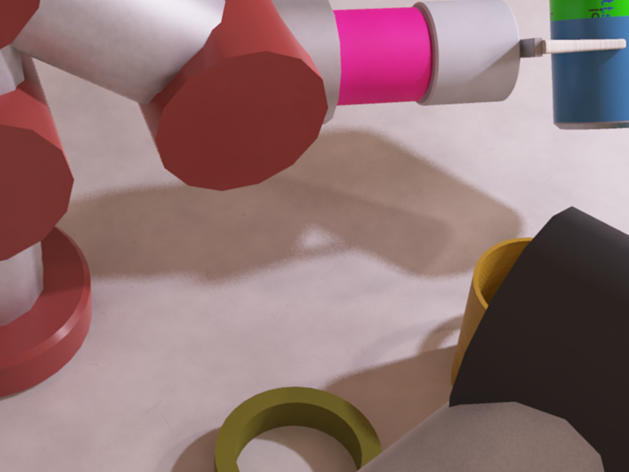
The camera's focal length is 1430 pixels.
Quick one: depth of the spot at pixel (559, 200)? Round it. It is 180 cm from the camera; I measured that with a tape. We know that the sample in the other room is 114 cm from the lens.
180 cm
